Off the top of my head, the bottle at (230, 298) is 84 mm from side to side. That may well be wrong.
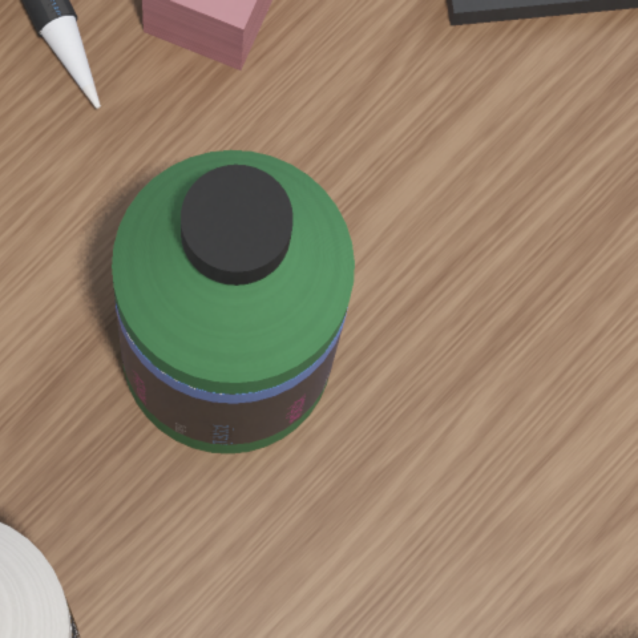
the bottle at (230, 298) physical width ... 67 mm
